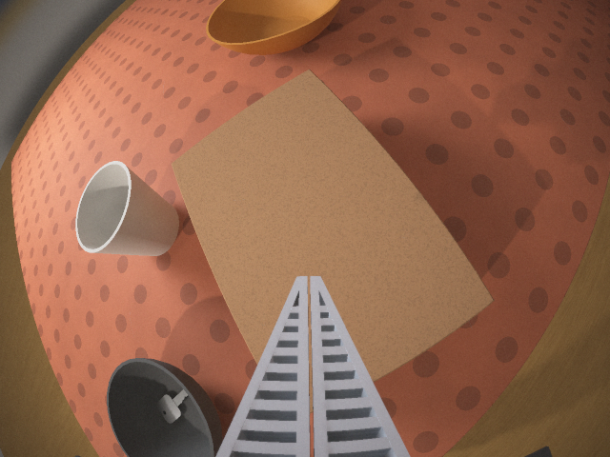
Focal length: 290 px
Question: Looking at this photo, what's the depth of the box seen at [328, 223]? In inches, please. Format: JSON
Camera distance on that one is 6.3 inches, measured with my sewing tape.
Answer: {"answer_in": 6.3}

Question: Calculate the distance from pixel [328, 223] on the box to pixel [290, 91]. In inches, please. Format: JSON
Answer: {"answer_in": 4.1}

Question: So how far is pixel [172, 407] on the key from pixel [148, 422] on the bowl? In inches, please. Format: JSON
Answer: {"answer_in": 1.5}

